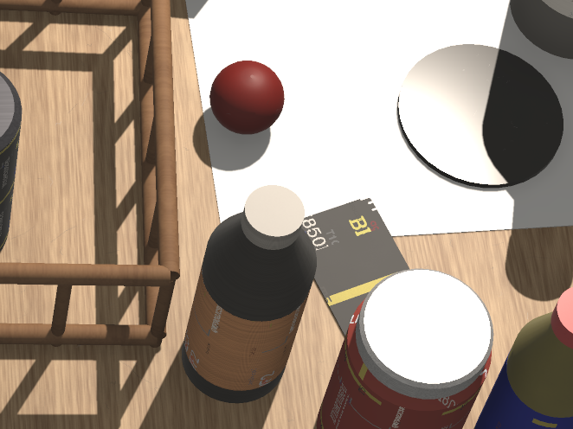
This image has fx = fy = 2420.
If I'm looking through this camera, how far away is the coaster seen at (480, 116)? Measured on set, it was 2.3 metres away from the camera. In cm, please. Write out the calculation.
Depth = 230.0 cm (given)
So the depth is 230.0 cm.
